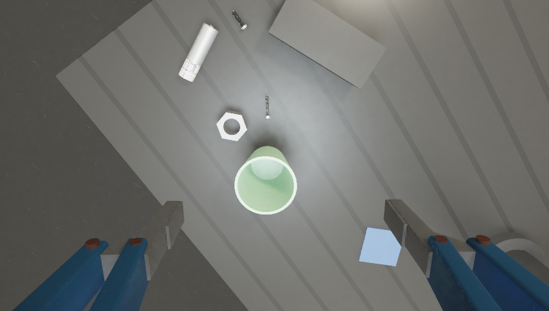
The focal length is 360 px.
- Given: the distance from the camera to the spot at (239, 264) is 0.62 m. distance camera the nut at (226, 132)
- 0.536 m
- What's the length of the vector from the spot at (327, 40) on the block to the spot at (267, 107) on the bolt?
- 0.133 m
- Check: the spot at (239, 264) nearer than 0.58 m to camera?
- No
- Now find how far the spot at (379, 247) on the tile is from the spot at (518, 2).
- 0.415 m
